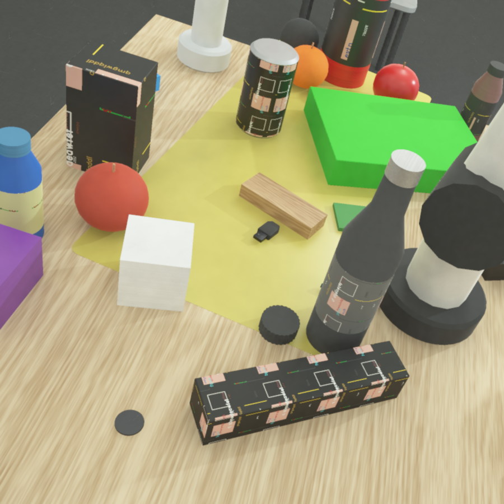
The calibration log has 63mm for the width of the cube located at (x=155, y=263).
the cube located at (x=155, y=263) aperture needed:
63mm.
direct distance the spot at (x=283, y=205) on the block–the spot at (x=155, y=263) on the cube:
222mm.
